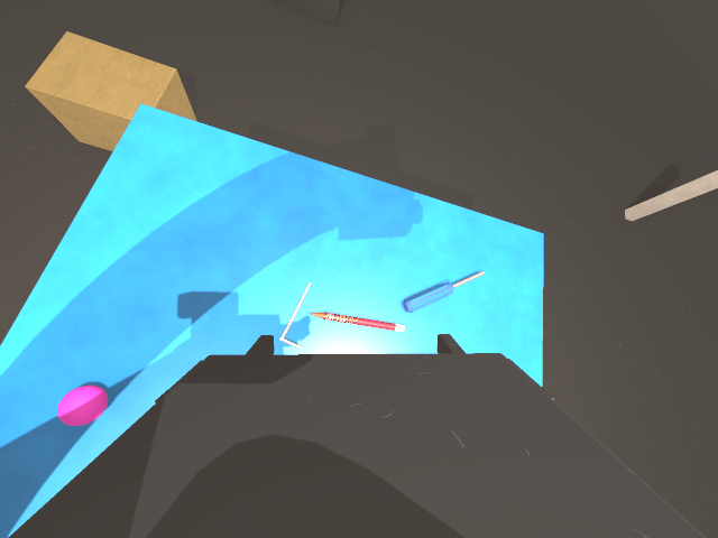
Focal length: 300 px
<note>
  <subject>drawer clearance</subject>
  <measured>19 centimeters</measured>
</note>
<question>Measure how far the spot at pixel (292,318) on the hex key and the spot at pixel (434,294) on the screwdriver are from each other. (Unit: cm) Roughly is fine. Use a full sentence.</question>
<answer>A straight line from the spot at pixel (292,318) on the hex key to the spot at pixel (434,294) on the screwdriver would be 20 centimeters long.</answer>
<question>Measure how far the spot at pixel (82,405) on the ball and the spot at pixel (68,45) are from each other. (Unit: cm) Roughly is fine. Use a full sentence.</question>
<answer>The segment joining the spot at pixel (82,405) on the ball and the spot at pixel (68,45) has a length of 143 centimeters.</answer>
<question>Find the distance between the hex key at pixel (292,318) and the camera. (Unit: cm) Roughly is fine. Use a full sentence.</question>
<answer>The depth of the hex key at pixel (292,318) is 38 centimeters.</answer>
